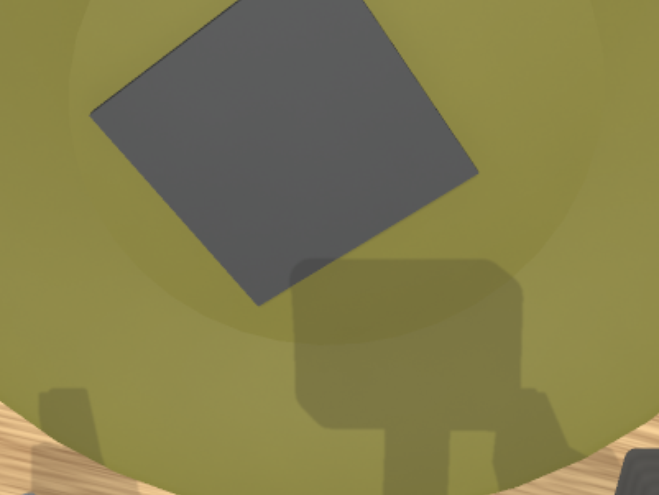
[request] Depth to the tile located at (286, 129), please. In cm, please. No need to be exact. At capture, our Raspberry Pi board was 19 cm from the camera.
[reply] 17 cm
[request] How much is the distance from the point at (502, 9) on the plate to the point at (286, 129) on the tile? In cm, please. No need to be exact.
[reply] 5 cm
